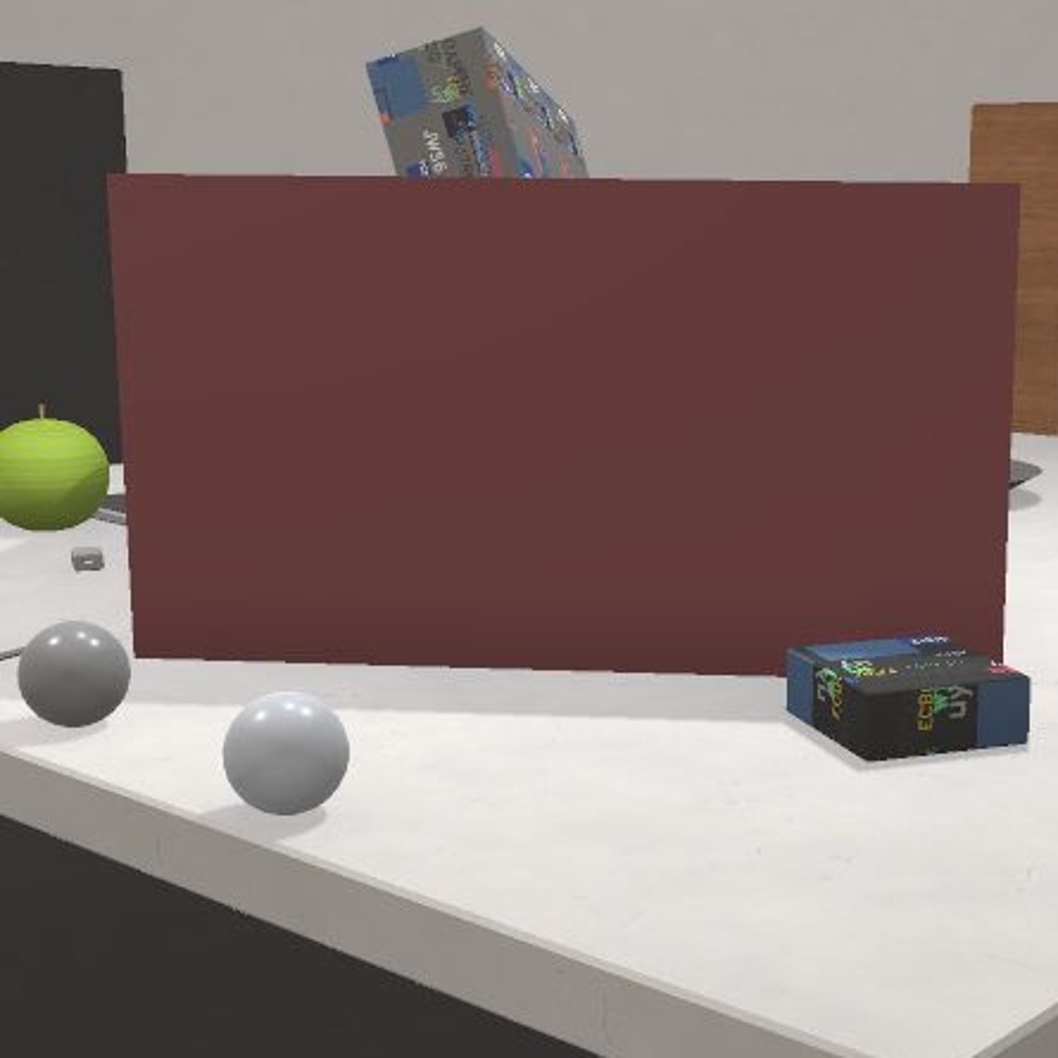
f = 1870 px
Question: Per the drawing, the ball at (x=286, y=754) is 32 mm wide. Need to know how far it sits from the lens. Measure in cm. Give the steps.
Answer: Physical span = 3.2 cm (given)
Opposite edges: (224, 753), (348, 753)
Span in pixels = 348 − 224 = 124 px
Distance from the camera = focal length × physical span ÷ span in pixels = 1870 × 3.2 ÷ 124 = 48.3 cm
